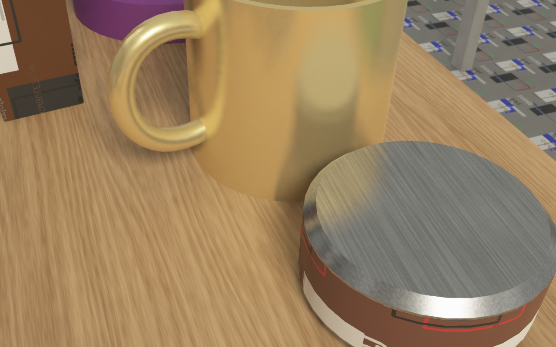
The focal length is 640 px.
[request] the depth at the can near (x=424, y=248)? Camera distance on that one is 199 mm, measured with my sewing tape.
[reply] 199 mm
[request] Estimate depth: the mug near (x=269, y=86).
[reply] about 233 mm
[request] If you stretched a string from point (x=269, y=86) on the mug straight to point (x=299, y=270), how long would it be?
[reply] about 67 mm
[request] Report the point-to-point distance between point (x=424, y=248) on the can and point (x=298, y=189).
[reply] about 76 mm
